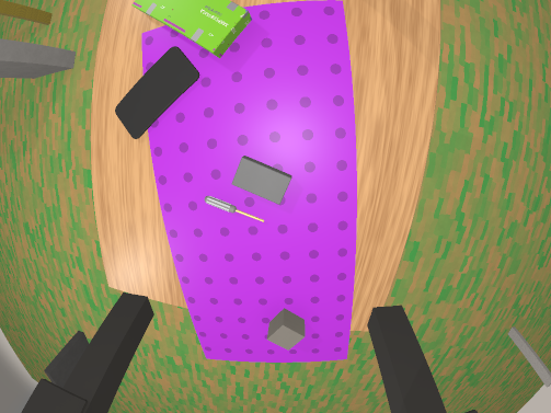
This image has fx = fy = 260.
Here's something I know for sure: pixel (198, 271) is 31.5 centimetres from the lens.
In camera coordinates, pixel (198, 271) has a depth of 31.5 centimetres.
